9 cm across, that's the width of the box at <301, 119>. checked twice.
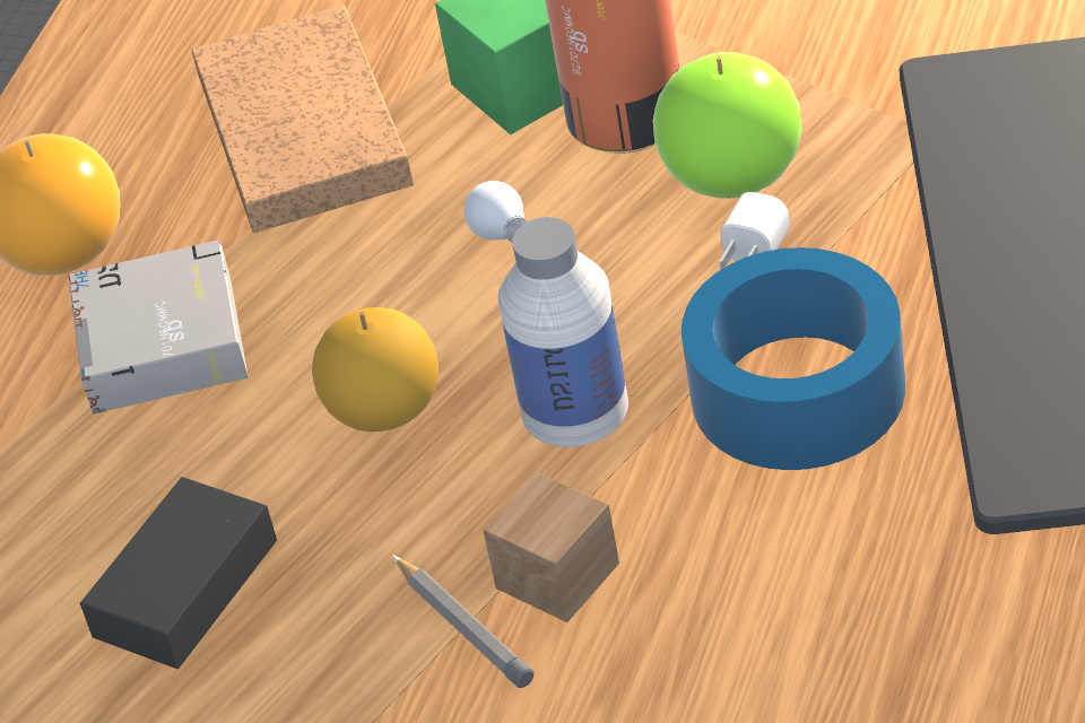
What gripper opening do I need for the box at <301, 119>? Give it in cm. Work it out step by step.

Physical span = 9.0 cm (from the question)
No estimate is needed, so the answer is 9.0 cm.
